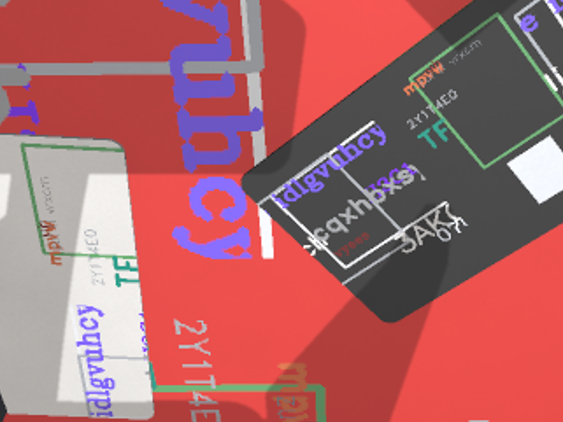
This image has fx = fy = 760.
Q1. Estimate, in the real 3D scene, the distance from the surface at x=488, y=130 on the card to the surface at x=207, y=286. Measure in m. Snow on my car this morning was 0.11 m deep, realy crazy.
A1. approx. 0.075 metres

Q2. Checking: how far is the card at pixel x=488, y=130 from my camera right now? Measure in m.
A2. approx. 0.154 metres

